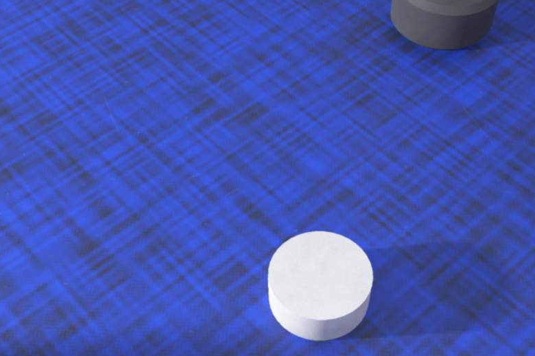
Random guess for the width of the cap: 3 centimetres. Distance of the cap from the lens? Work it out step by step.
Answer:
True size ≈ 5.1 cm
Edge pixels: (269, 285), (371, 285)
Apparent size = 371 - 269 = 102 px
Focal length ≈ 710 px
Distance from the camera = focal length * true size / apparent size = 710 * 5.1 / 102 = 35.5 cm
